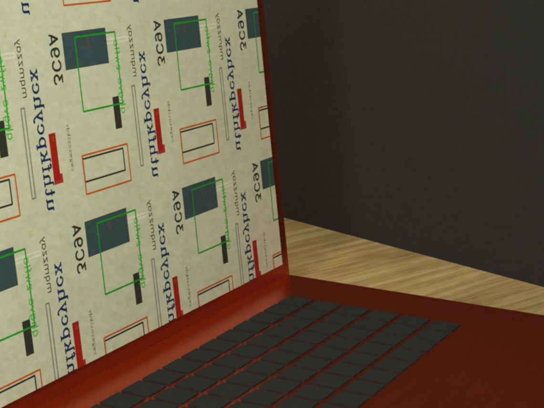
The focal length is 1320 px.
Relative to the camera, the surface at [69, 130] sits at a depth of 66 cm.
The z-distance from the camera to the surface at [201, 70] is 77 cm.
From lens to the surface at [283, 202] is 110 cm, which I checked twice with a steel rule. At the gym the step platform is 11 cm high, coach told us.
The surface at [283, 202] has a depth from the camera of 110 cm.
